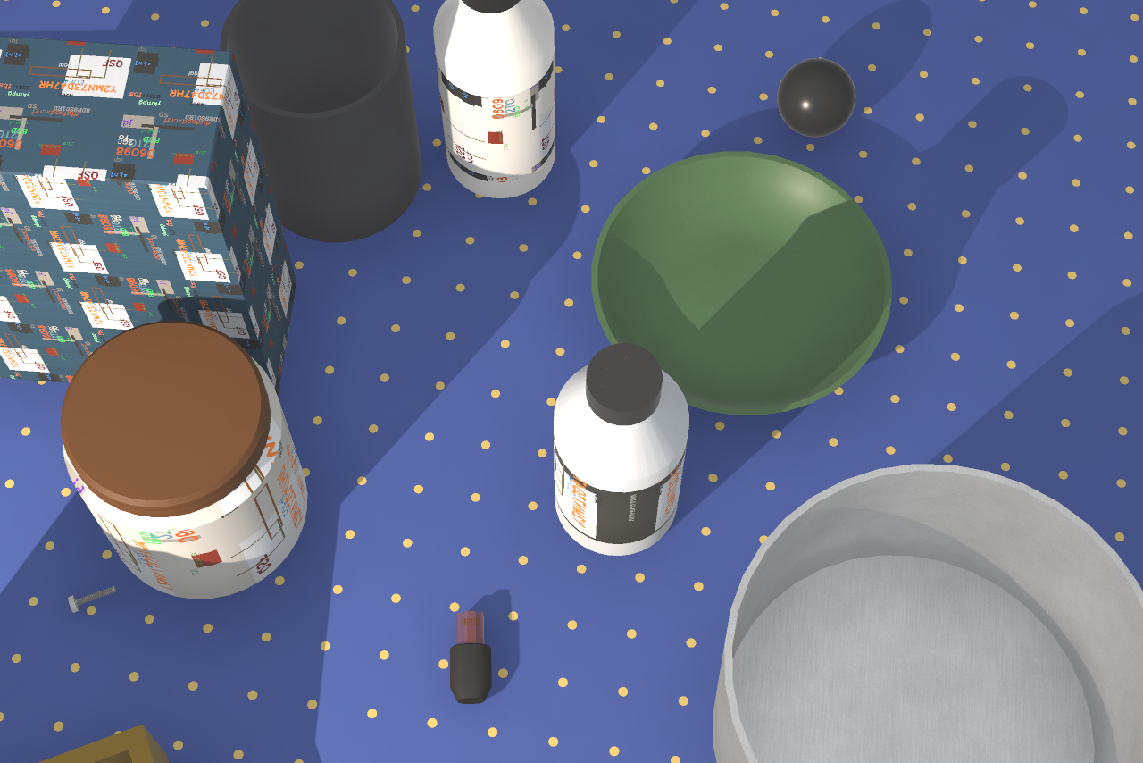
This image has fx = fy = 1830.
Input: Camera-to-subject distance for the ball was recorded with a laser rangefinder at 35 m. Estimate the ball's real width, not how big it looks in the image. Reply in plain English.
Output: Close to 1.5 inches.
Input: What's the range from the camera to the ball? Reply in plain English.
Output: That 35 m doesn't fit this picture. I'd estimate 34.7 inches.
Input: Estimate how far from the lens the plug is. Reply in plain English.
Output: That's 30.7 inches.
